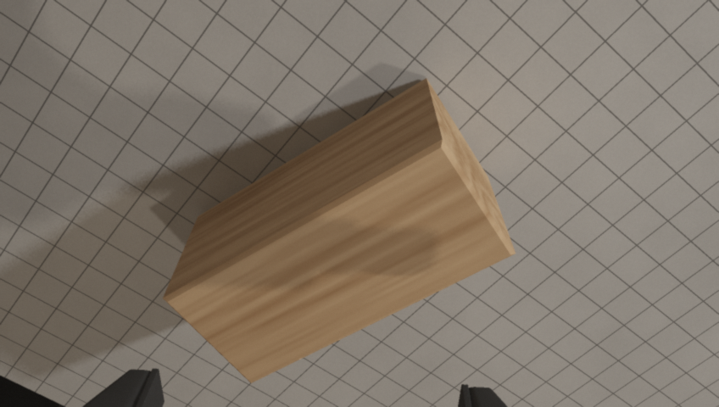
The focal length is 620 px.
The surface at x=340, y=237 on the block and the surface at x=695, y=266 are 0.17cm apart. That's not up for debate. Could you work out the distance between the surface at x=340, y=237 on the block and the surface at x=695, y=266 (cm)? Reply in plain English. That 0.17cm doesn't fit this picture. I'd estimate 14.4cm.
